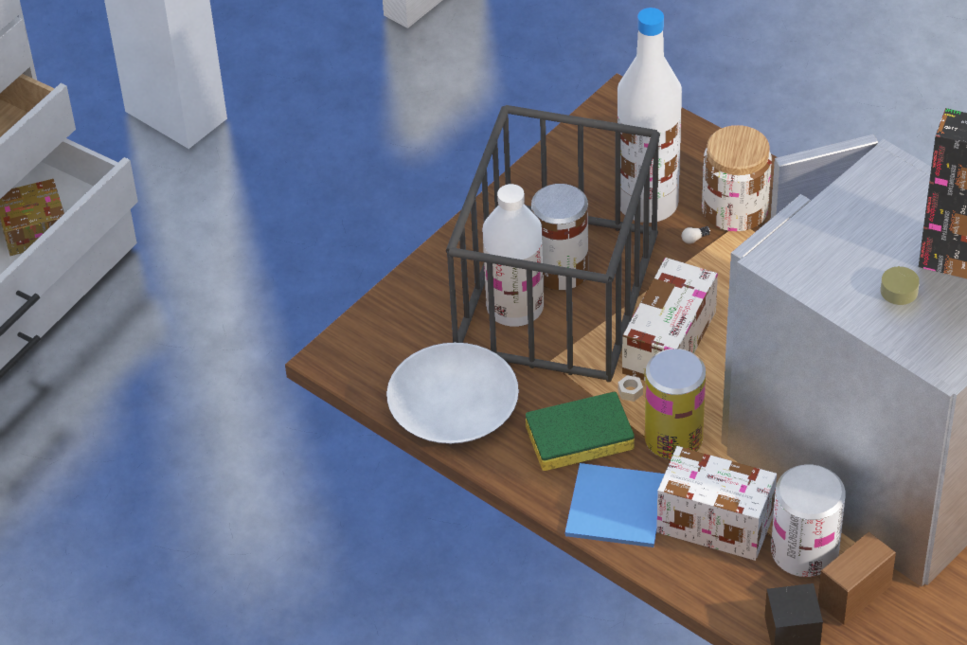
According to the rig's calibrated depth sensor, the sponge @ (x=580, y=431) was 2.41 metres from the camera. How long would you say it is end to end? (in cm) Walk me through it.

Depth: about 241.0 cm (your figure)
Opposite edges: (531, 442), (627, 419)
Size in the image = sqrt((627 - 531)^2 + (442 - 419)^2) = 99 px
Focal length: about 2570 px
Real size = depth * size in the image / focal length = 241.0 * 99 / 2570 = 9.3 cm
